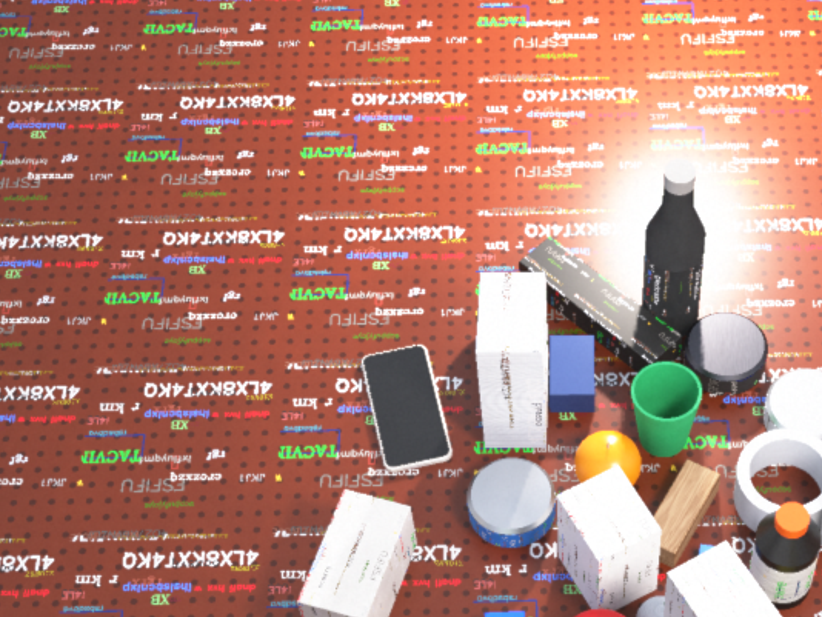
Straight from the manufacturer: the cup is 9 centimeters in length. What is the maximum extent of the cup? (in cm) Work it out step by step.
Physical span = 9.0 cm (from the question)
Answer: 9.0 cm
